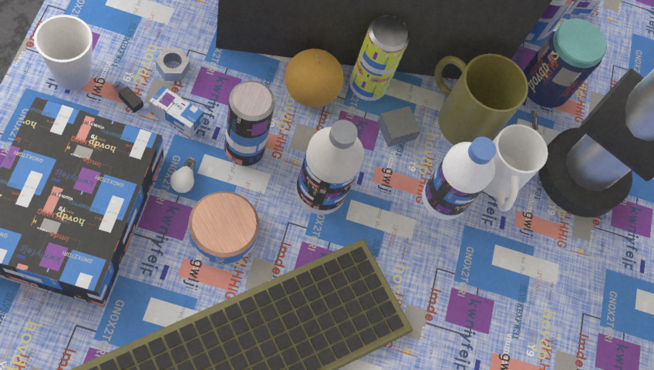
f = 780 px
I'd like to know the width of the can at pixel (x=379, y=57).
5 cm.

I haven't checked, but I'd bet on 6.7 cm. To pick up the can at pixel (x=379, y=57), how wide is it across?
5 cm.

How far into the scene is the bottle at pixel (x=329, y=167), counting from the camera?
89 cm.

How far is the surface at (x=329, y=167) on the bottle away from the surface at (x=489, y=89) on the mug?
30.9 cm.

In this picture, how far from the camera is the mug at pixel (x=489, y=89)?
107.5 cm.

